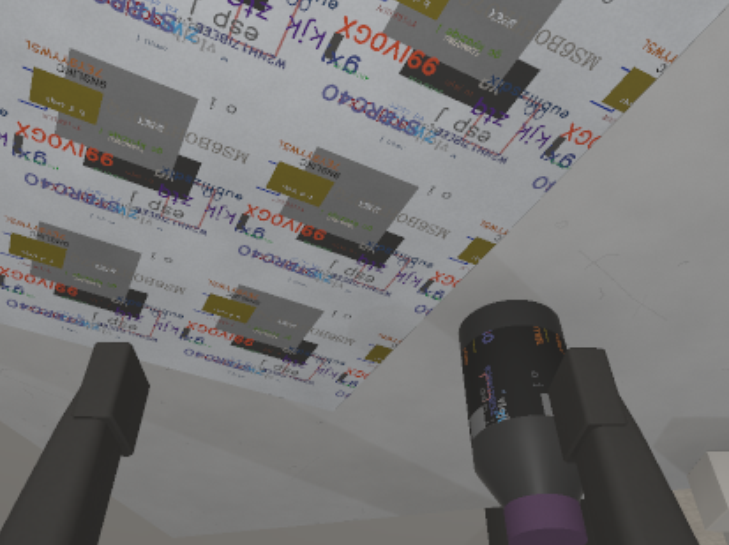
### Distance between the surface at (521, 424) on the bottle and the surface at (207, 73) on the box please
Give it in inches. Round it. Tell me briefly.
Around 7 in, point to point.

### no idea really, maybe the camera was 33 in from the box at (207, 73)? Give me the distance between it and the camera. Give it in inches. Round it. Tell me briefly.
Maybe 6 in.

